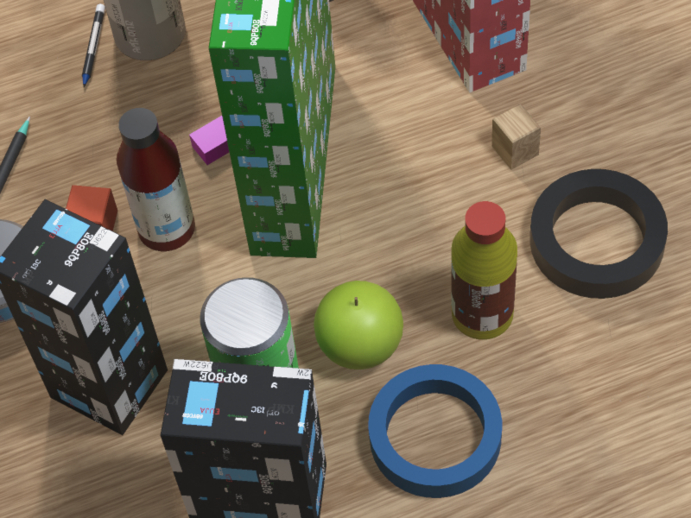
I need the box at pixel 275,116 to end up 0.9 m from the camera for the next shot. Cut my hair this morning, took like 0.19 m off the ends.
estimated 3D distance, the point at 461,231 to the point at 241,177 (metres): 0.18
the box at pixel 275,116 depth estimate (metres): 1.23
